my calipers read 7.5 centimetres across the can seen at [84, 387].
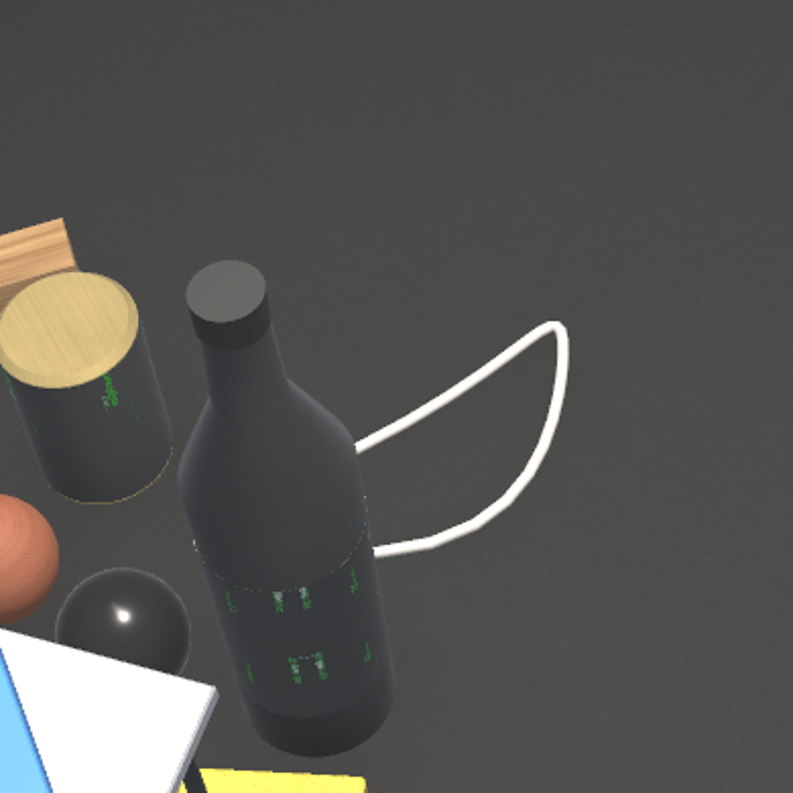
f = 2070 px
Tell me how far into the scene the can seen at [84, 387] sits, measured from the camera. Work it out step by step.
Actual size = 7.5 cm, as given
Opposite edges: (19, 410), (152, 366)
Size in pixels = √((152 − 19)² + (410 − 366)²) = 140 px
Depth = focal length × actual size / size in pixels = 2070 × 7.5 / 140 = 110.9 cm
